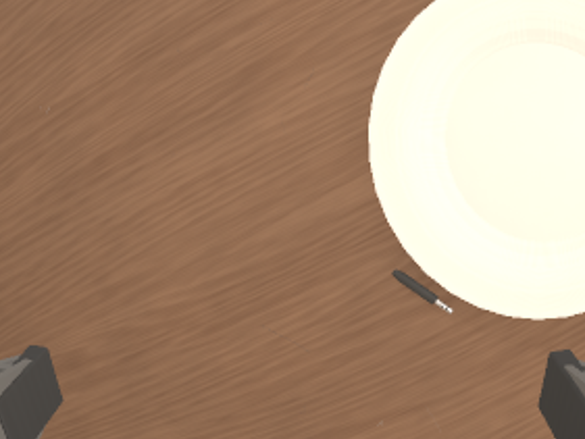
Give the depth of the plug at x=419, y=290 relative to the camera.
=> 32.3 centimetres
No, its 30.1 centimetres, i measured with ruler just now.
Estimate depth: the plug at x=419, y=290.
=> 30.1 centimetres
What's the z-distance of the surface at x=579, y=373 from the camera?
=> 8 centimetres
